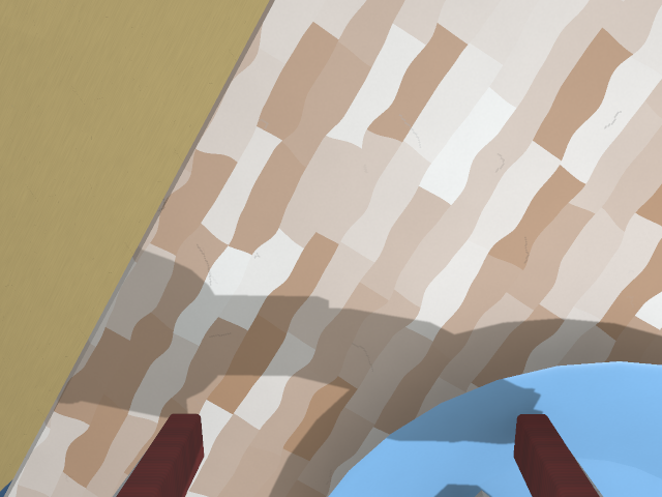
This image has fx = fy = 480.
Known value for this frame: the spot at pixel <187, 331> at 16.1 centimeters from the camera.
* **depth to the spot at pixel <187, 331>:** 16.1 centimeters
